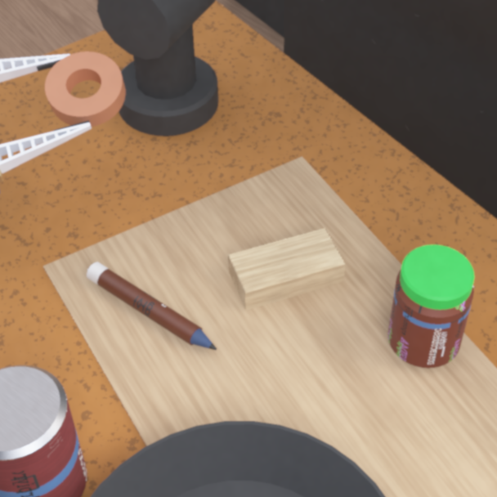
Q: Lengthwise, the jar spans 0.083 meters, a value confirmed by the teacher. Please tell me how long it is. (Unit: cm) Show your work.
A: True size ~ 8.3 cm (given)
No estimate is needed, so the answer is 8.3 cm.
